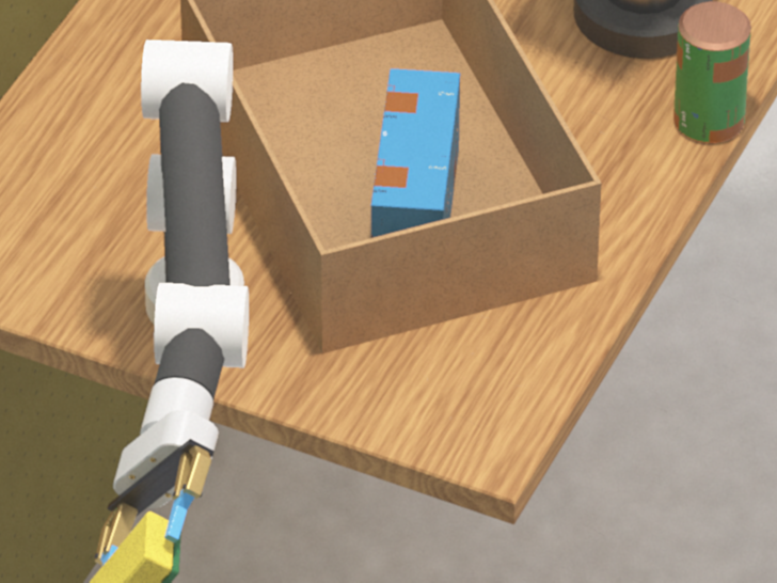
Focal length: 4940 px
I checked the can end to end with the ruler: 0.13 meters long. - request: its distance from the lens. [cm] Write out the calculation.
True size ≈ 13.0 cm (from the question)
Edge pixels: (708, 142), (716, 3)
Size in the image = √((716 - 708)² + (142 - 3)²) = 139 px
Depth = focal length · true size / size in the image = 4940 · 13.0 / 139 = 462.0 cm
